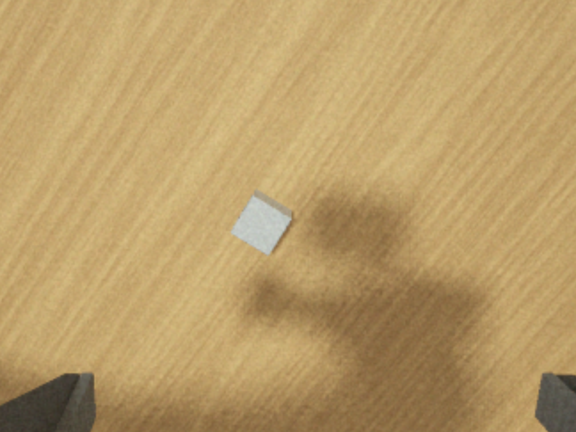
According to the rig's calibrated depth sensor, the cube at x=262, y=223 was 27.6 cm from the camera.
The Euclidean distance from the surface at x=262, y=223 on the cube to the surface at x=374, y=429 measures 15.1 cm.
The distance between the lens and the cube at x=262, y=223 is 27.6 cm.
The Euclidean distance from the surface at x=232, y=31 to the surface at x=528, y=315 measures 23.1 cm.
